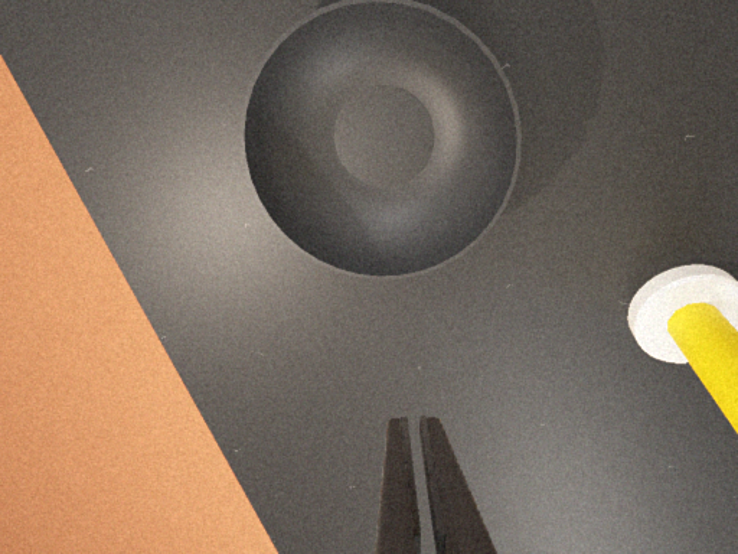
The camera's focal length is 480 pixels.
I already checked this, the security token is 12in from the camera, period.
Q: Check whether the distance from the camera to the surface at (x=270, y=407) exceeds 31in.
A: no
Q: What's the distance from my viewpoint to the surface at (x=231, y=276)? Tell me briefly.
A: Looks like 18.3in.
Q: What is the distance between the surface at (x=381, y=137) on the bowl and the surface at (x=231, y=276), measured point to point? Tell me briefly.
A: Approximately 7.8in.
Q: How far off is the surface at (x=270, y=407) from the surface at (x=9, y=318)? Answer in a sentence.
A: It's about 49.6in.
